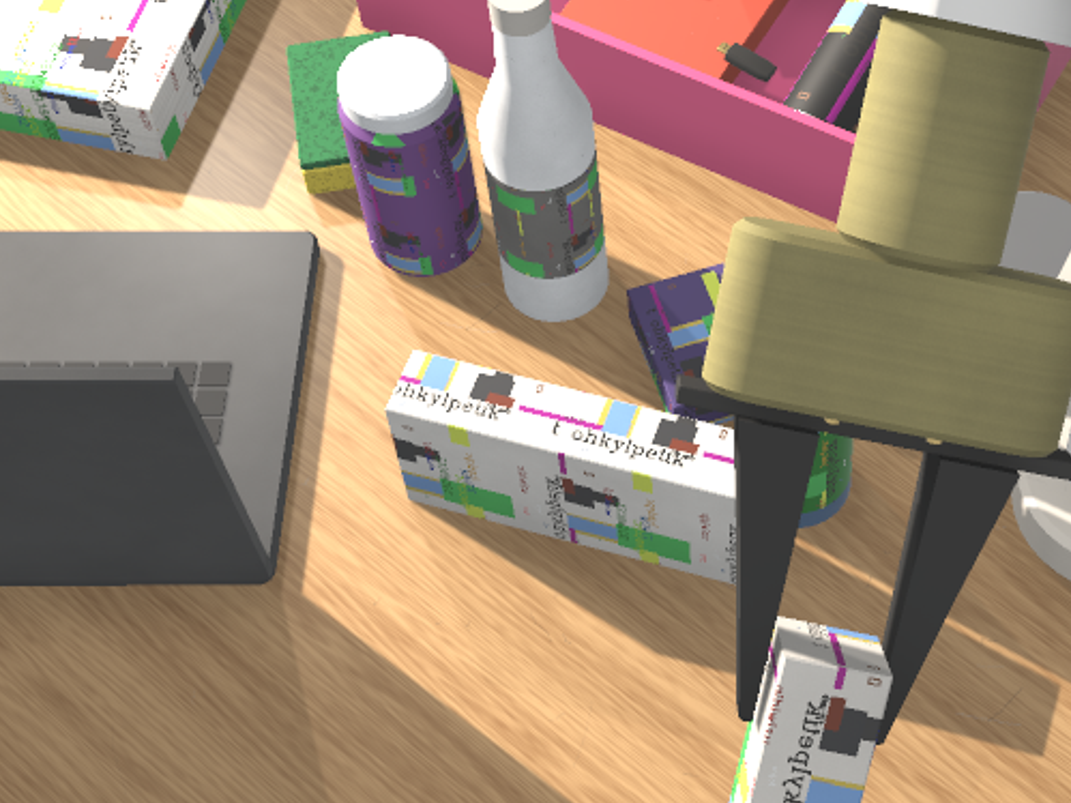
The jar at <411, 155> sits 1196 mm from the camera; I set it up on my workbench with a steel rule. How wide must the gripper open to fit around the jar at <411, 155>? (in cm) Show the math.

Depth = 119.6 cm, as given
Opposite edges: (352, 167), (467, 144)
Span in pixels = sqrt((467 - 352)^2 + (167 - 144)^2) = 117 px
Focal length ≈ 2210 px
Actual span = depth * span in pixels / focal length = 119.6 * 117 / 2210 = 6.3 cm
